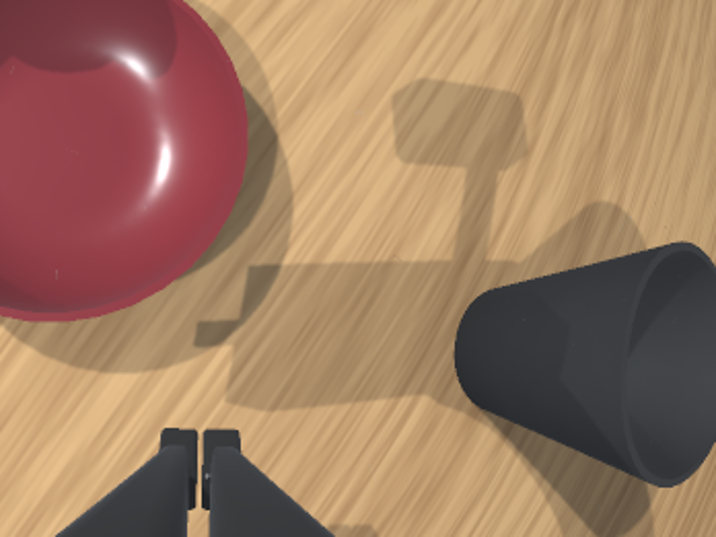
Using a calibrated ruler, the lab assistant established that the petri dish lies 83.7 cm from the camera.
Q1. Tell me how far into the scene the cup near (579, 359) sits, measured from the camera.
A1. 19.2 cm

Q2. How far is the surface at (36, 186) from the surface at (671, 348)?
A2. 26.4 cm

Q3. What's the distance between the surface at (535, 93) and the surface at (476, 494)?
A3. 20.9 cm

